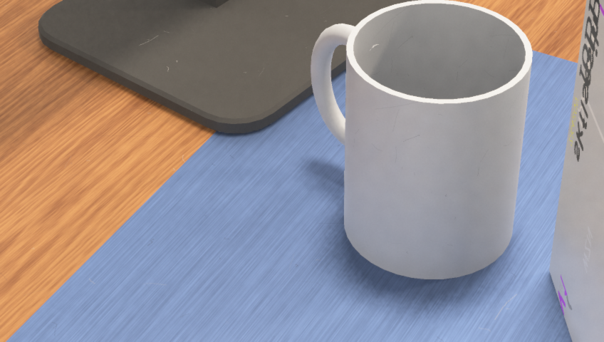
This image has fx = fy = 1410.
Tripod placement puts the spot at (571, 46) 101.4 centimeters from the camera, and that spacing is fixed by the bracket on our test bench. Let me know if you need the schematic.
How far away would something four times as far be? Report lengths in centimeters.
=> 405.6
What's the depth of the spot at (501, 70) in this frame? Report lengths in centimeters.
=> 82.6
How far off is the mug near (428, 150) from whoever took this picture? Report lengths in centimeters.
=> 76.6
